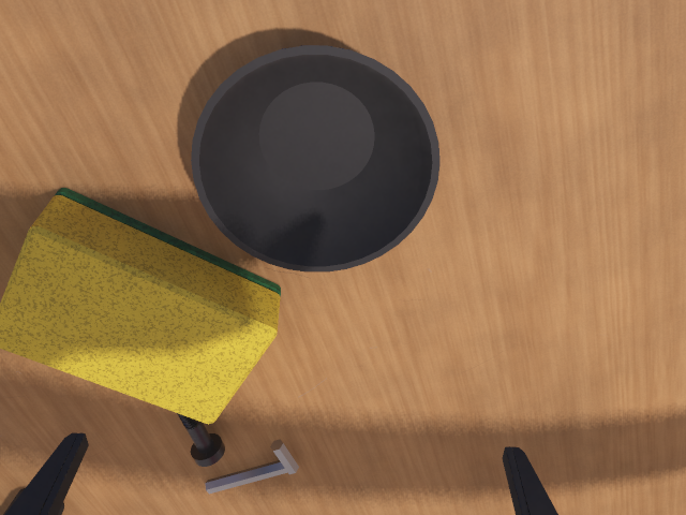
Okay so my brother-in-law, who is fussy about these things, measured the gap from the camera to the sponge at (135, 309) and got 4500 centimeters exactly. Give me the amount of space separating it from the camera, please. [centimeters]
That 4500 centimeters doesn't fit this picture. I'd estimate 27.2 centimeters.
